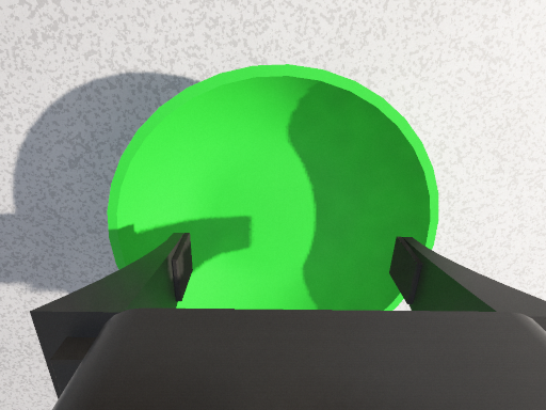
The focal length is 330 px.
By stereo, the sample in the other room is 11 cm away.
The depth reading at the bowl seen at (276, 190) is 13.1 cm.
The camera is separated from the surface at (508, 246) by 15.2 cm.
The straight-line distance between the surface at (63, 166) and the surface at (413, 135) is 12.5 cm.
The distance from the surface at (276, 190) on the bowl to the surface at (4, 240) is 11.5 cm.
